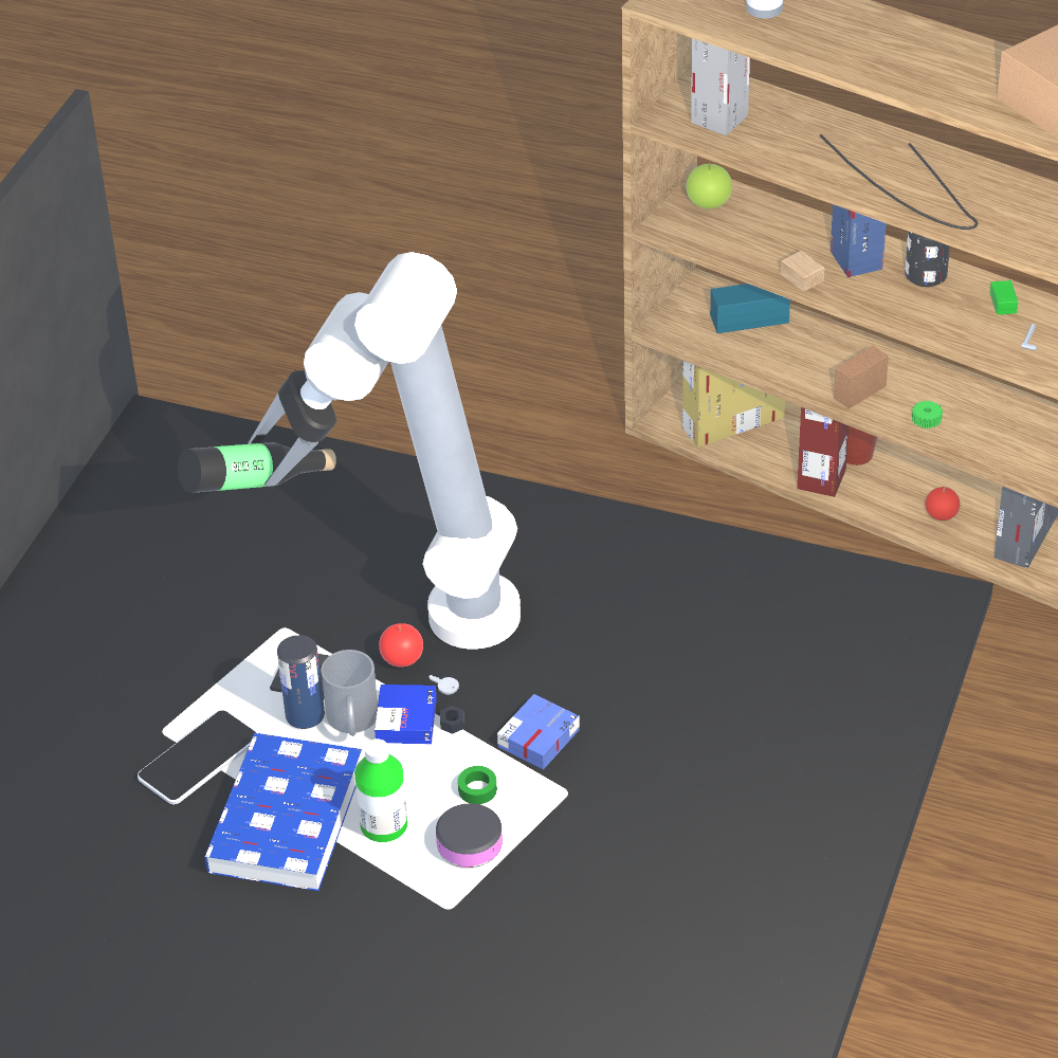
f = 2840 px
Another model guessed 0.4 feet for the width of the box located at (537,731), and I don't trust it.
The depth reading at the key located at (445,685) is 12.7 feet.
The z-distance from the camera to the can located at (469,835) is 11.9 feet.
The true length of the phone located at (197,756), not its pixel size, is 0.5 feet.
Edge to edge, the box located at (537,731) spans 0.3 feet.
